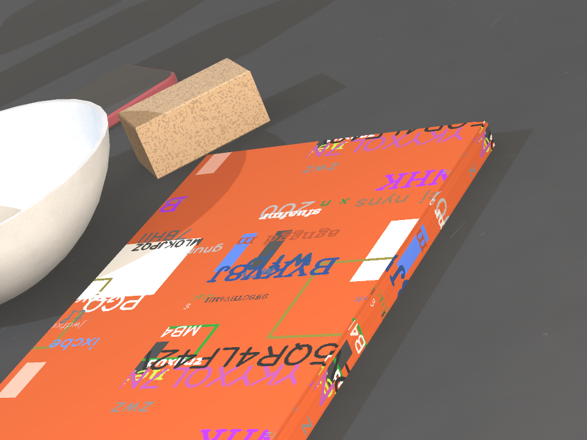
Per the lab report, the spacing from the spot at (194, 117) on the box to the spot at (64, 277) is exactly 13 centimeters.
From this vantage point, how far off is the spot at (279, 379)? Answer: about 62.5 centimeters
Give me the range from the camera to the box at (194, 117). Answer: about 89.2 centimeters
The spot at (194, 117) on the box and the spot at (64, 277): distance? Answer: 13 centimeters
